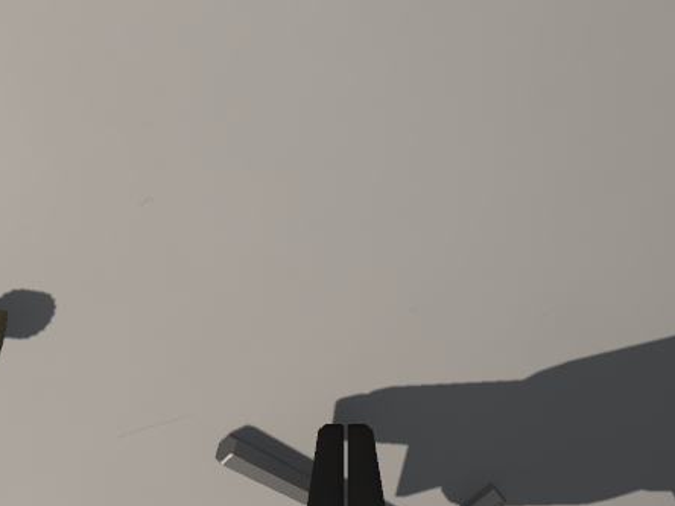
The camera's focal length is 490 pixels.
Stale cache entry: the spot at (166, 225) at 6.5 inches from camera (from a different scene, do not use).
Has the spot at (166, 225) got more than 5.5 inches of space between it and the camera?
Nope.
